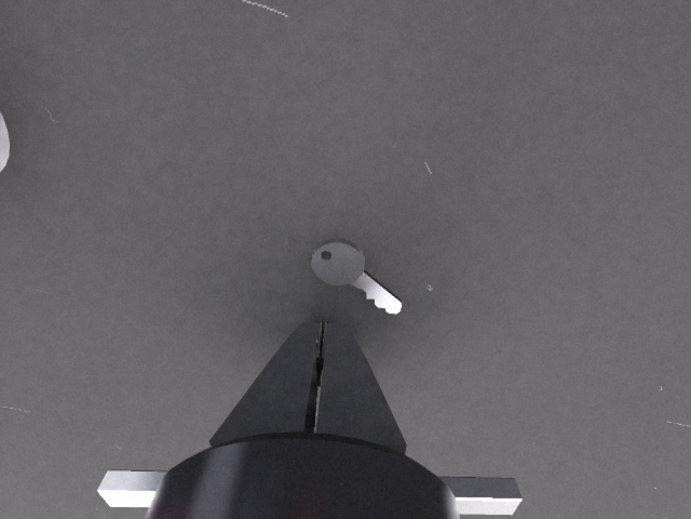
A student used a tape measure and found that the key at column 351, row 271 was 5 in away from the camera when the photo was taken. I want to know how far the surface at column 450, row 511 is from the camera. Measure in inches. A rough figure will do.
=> 3
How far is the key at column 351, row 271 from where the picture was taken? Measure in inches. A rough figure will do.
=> 5
